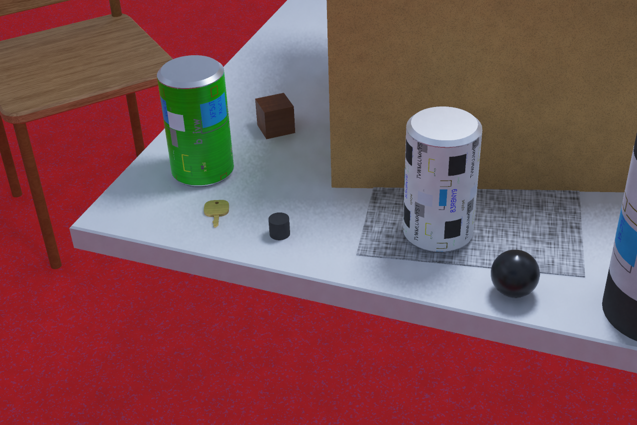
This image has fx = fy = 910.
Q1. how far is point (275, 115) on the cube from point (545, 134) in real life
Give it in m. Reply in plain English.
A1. It's about 0.296 m.

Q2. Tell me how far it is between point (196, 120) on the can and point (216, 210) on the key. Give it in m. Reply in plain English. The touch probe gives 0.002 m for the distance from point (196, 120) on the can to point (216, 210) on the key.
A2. It looks closer to 0.091 m, so I'd double-check that 0.002 m.

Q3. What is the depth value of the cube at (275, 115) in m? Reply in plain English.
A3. 1.002 m.

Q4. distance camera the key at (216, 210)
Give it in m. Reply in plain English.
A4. The camera is 0.903 m from the key at (216, 210).

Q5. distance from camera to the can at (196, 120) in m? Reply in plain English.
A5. The camera is 0.891 m from the can at (196, 120).

